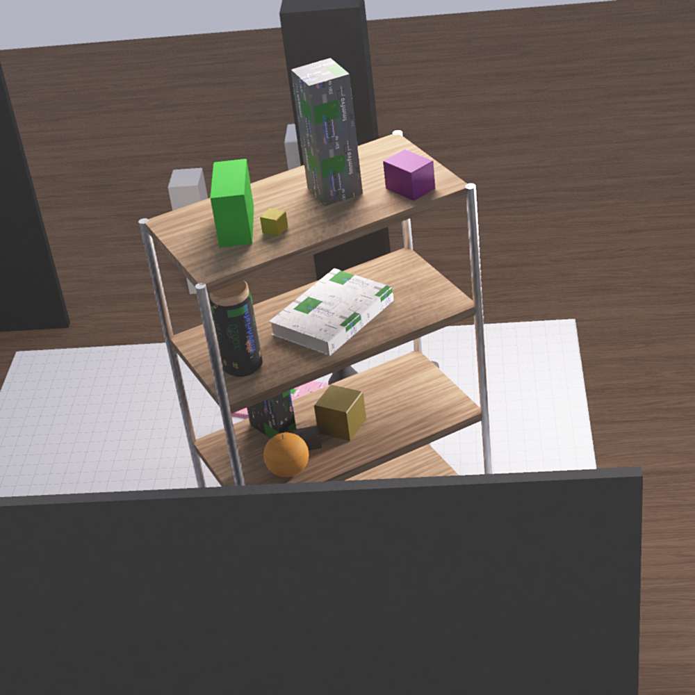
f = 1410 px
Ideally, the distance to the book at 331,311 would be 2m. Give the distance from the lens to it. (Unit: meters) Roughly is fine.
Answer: 2.3m or so.
